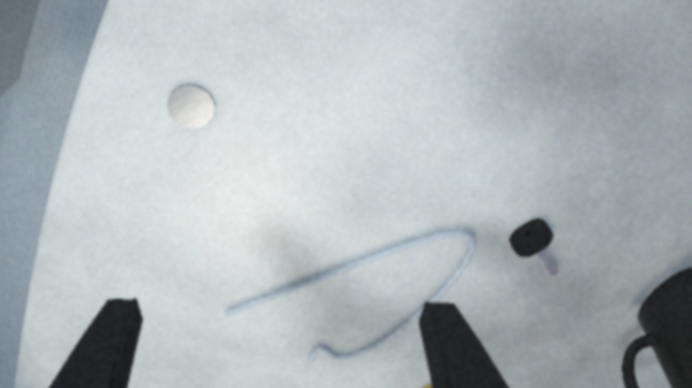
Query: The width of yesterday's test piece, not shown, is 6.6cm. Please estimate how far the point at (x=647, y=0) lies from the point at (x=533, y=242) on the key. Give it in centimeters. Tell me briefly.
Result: approx 14.6cm
